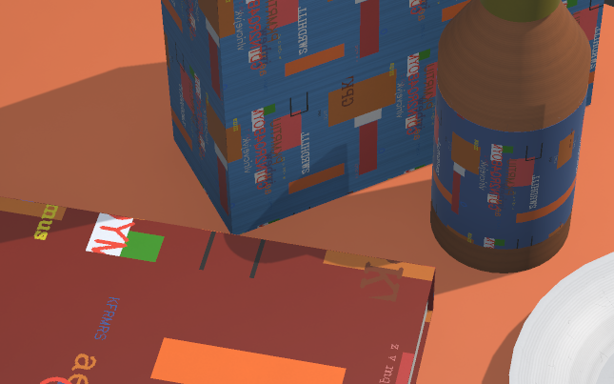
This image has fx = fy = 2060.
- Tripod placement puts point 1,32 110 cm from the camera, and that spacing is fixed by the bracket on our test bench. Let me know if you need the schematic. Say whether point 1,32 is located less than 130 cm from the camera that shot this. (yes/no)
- Yes
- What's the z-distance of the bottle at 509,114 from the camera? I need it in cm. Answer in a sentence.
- The depth is 90 cm.
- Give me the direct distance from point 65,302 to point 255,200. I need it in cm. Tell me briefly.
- 11 cm
